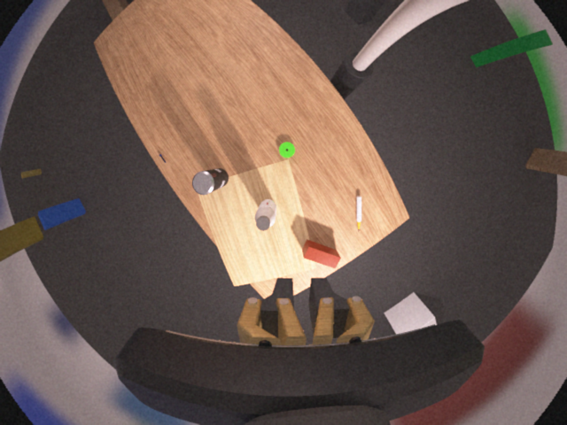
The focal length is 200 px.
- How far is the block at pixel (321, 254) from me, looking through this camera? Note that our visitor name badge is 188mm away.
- 545mm.
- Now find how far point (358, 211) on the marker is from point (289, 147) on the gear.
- 263mm.
